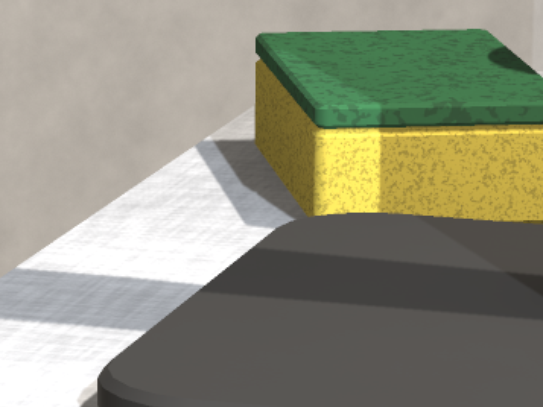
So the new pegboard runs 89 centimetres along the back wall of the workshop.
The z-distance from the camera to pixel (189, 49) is 349 centimetres.
